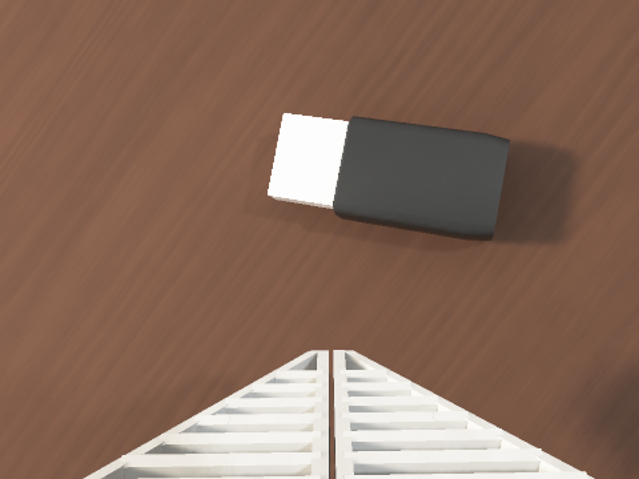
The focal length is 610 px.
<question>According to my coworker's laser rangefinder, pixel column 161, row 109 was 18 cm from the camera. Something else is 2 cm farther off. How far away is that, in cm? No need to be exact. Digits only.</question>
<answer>20</answer>
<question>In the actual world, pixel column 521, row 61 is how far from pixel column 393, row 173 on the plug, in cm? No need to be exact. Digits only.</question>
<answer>5</answer>
